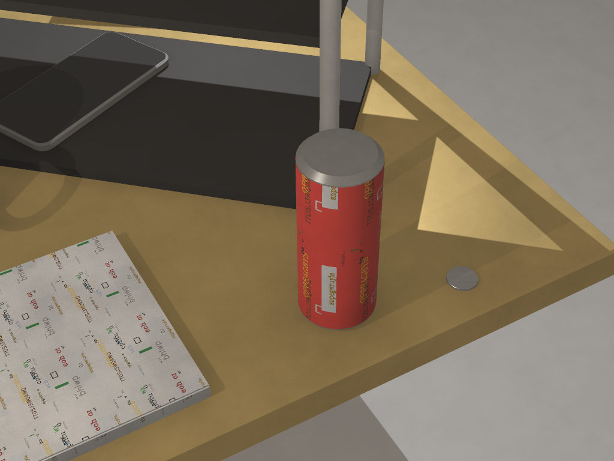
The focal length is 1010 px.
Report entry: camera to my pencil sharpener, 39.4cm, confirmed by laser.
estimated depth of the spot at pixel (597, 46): 215.4cm
